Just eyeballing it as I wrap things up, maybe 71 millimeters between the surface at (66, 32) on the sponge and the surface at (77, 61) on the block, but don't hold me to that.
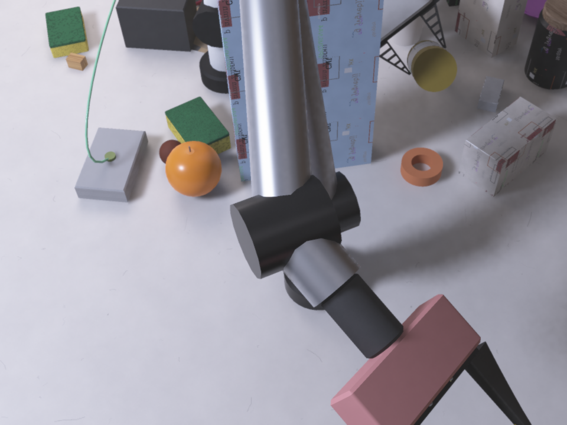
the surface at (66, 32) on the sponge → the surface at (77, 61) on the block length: 73 millimeters
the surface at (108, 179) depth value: 1113 millimeters
